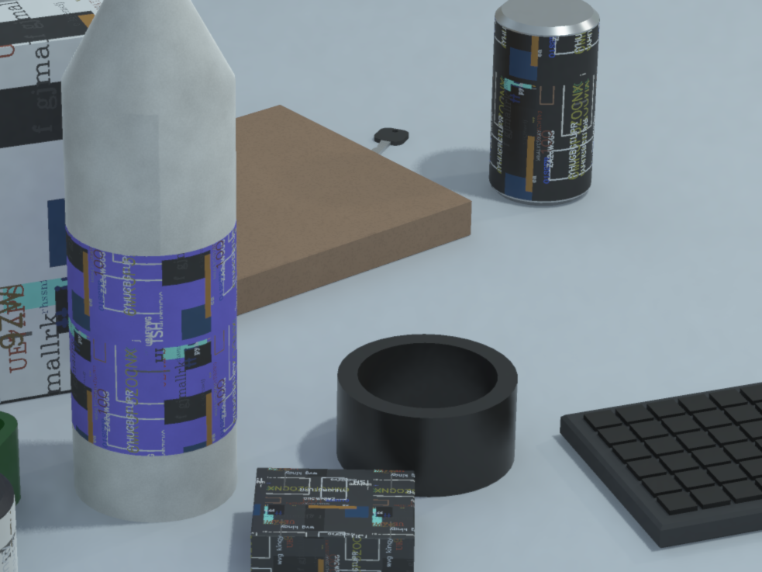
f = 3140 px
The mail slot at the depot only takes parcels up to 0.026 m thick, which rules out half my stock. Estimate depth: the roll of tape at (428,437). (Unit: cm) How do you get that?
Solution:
True size: about 9.6 cm
Endpoints: (336, 413), (515, 417)
Size in pixels = sqrt((515 - 336)^2 + (417 - 413)^2) = 179 px
Depth = focal length * true size / size in pixels = 3140 * 9.6 / 179 = 168.4 cm
